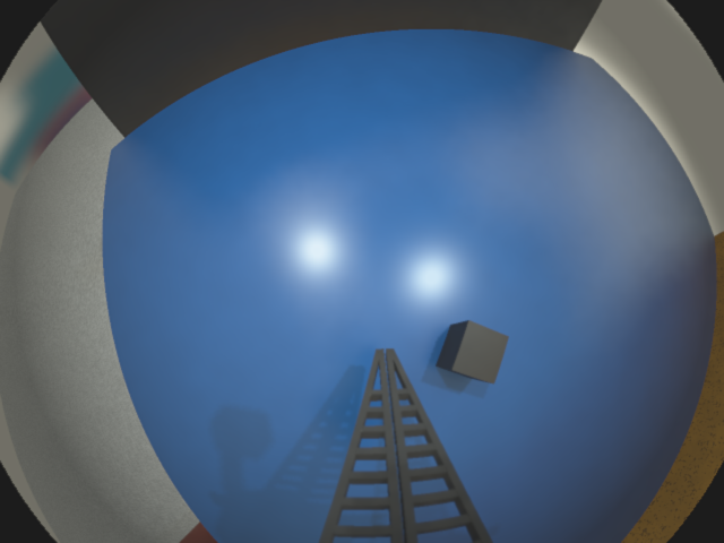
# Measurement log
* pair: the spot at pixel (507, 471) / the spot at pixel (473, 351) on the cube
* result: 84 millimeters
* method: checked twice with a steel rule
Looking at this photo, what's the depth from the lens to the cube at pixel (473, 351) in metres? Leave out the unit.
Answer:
0.09
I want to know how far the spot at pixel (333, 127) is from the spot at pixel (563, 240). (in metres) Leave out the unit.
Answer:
0.171
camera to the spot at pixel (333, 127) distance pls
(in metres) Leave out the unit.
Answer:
0.147
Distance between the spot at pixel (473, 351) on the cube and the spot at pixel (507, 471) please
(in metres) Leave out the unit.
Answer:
0.084
